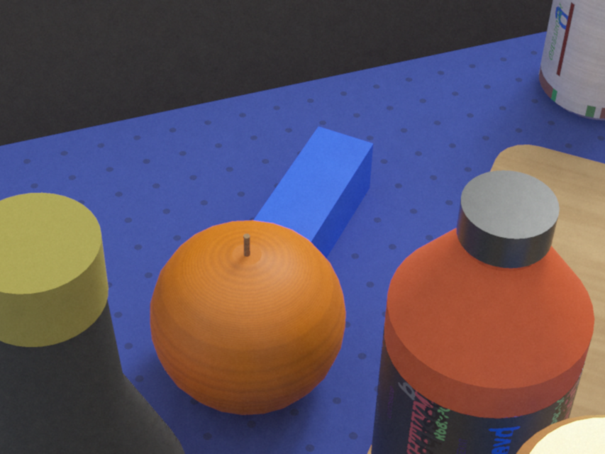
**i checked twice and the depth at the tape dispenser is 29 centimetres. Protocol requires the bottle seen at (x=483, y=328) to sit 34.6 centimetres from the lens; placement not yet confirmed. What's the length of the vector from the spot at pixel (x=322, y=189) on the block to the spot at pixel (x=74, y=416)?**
approx. 29.9 centimetres

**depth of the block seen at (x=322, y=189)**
approx. 57.5 centimetres

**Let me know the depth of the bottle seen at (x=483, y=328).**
approx. 39.3 centimetres

